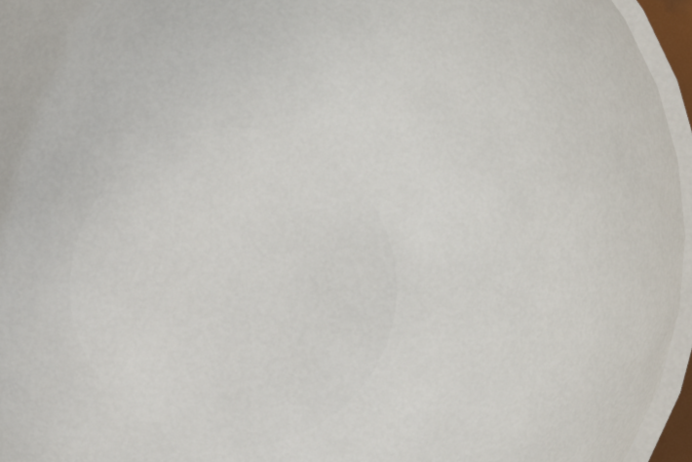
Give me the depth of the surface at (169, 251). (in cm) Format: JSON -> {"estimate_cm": 43}
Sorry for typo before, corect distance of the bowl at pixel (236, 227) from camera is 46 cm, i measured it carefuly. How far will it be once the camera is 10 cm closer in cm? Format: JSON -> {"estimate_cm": 36}
